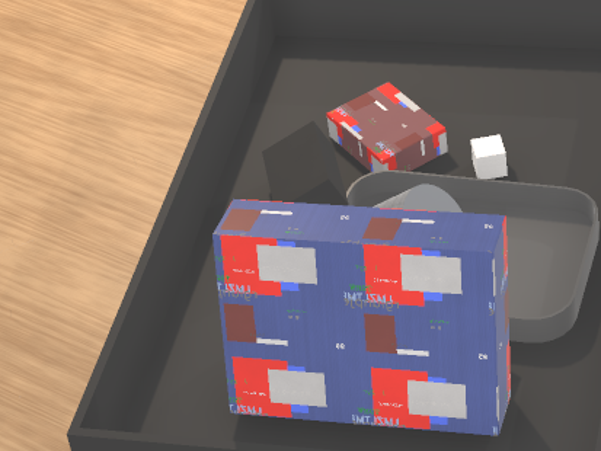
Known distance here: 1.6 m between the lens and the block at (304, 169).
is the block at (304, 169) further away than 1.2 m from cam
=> Yes
